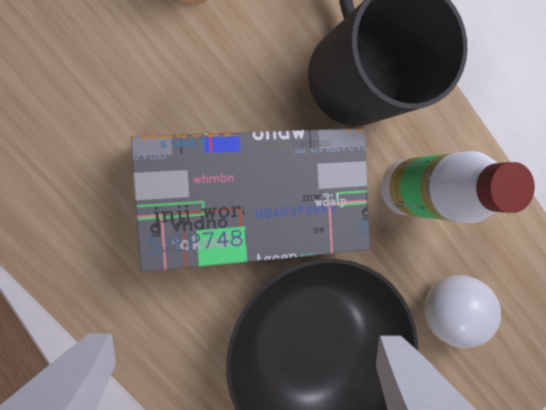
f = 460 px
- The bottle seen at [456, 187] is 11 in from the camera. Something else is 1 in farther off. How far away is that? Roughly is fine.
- 12 in
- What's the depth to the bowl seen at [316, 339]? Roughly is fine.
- 14 in
